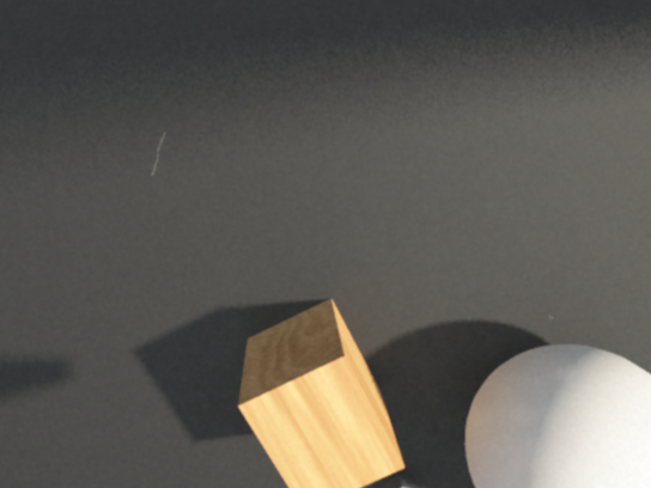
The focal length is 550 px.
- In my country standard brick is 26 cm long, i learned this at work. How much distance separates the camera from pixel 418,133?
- 16 cm
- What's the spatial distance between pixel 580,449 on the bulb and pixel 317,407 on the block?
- 6 cm
